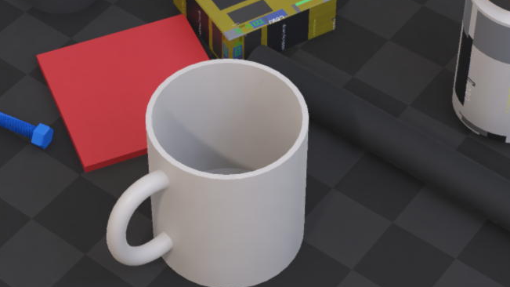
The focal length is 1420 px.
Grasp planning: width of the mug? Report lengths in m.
0.088 m
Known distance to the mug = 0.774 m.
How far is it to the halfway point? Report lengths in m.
0.387 m
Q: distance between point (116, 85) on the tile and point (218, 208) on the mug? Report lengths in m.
0.184 m
